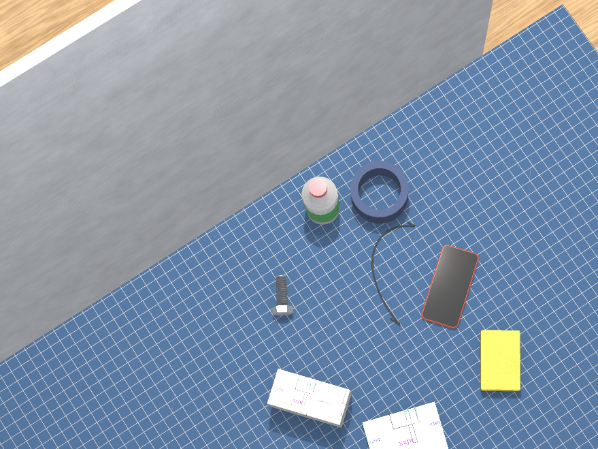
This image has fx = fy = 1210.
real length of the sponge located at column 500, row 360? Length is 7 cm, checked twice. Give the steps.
True span ≈ 7.0 cm (as stated)
No estimate is needed, so the answer is 7.0 cm.
